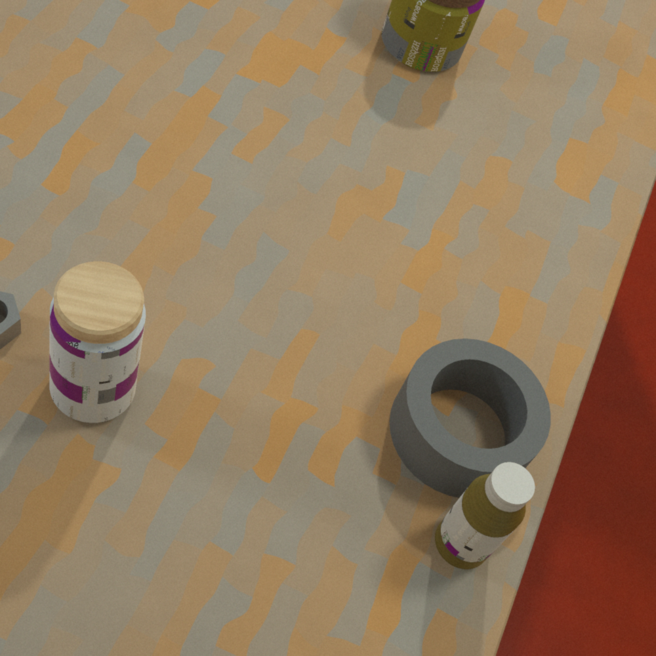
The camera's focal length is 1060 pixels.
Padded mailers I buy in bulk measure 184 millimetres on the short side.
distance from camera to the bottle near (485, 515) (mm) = 710
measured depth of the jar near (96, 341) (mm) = 678
